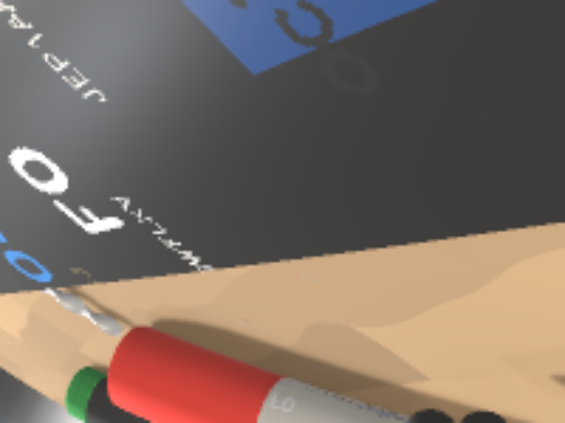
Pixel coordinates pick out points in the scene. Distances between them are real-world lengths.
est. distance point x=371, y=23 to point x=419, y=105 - 0.5 cm.
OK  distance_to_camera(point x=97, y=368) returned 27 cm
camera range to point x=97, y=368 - 27 cm.
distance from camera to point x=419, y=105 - 3.7 cm.
